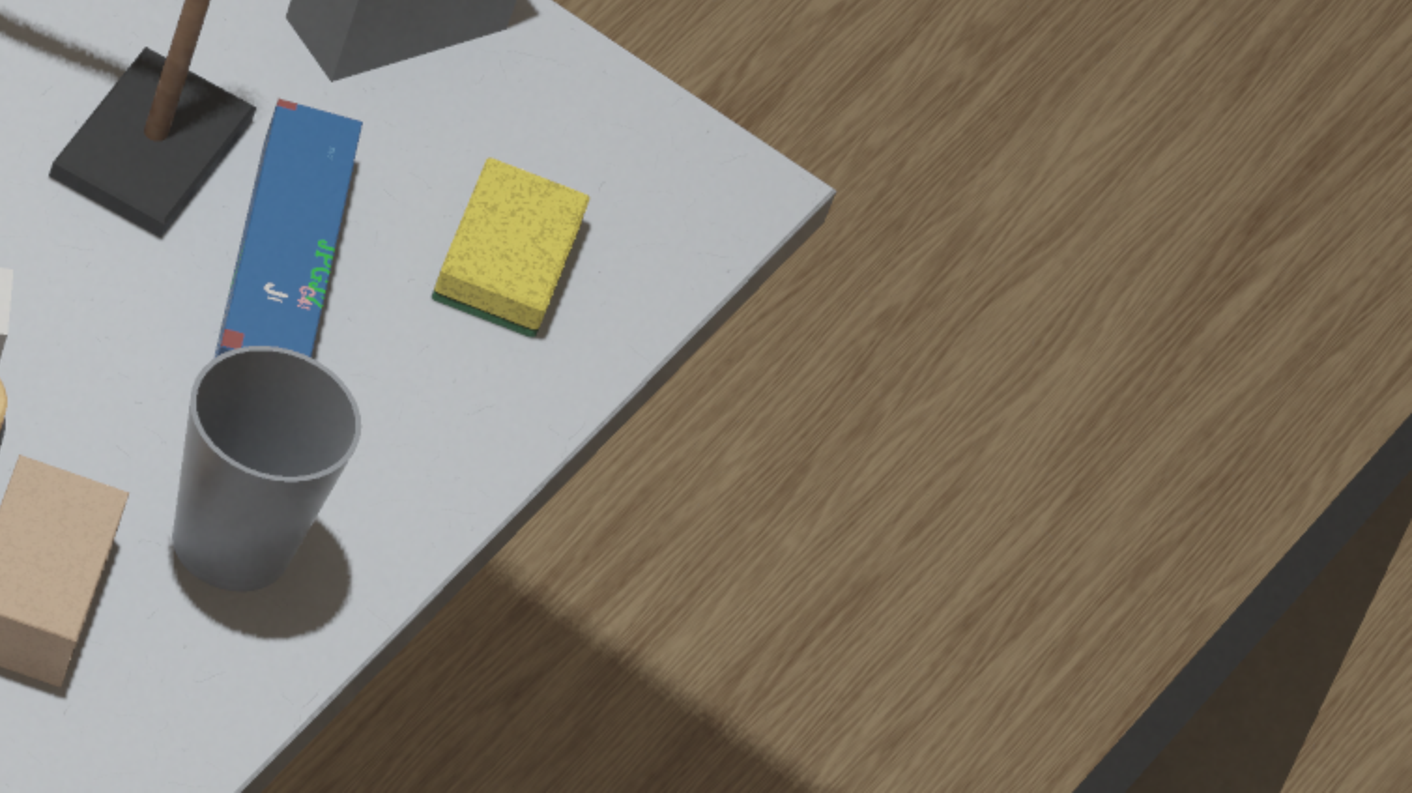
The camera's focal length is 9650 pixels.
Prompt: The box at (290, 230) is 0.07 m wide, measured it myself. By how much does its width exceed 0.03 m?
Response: 0.04 m

